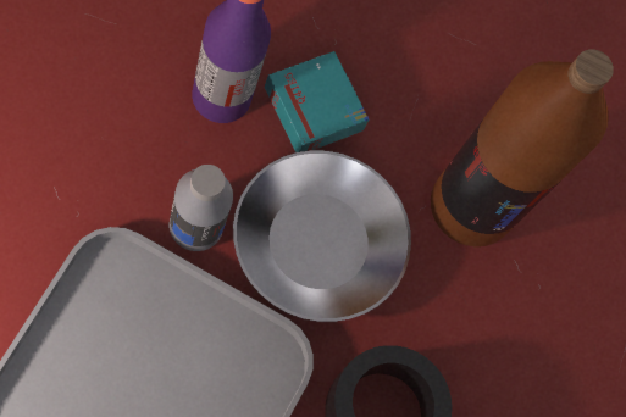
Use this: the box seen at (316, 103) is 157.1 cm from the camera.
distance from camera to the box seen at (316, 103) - 157.1 cm
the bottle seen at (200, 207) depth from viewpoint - 140.2 cm
